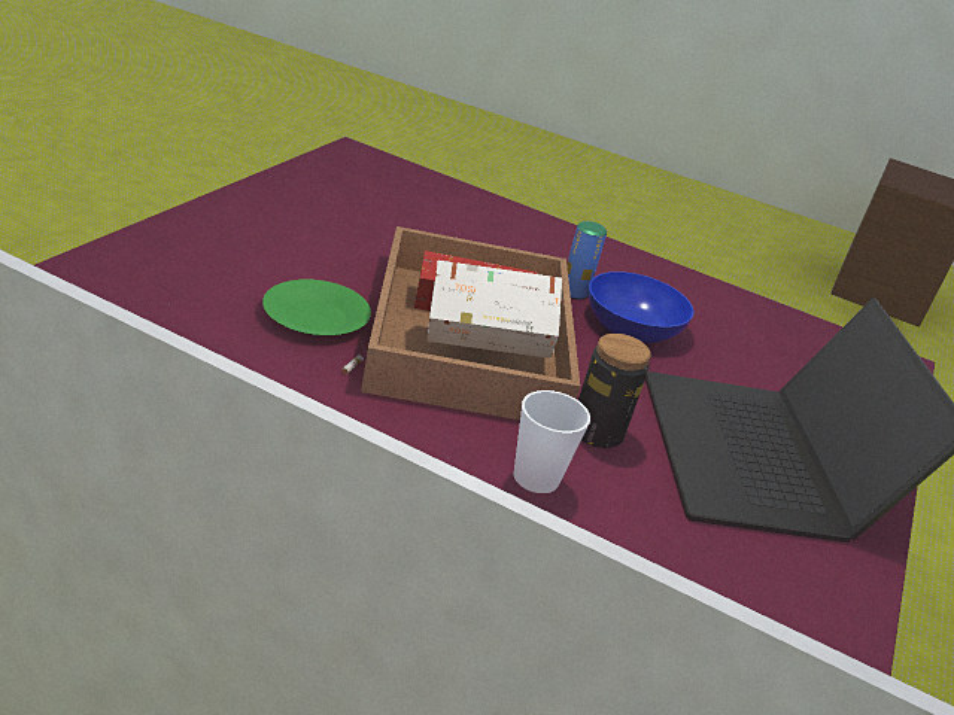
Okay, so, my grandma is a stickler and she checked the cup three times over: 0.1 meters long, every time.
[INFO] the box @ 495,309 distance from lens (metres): 1.09
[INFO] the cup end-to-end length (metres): 0.1
